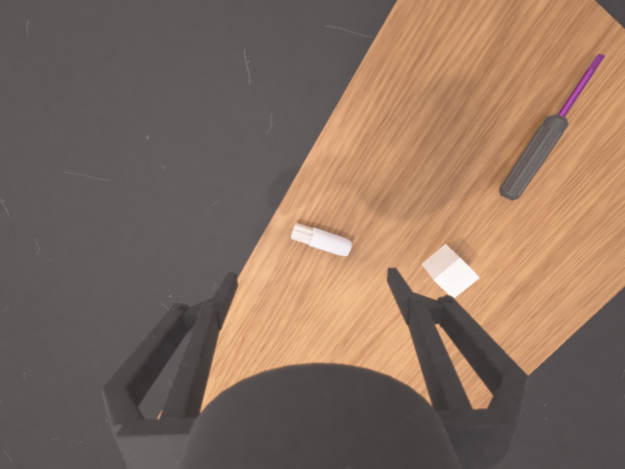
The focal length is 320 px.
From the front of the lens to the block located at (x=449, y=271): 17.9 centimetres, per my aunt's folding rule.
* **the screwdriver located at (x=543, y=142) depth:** 16.2 centimetres
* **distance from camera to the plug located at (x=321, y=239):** 17.8 centimetres
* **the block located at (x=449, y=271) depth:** 17.9 centimetres
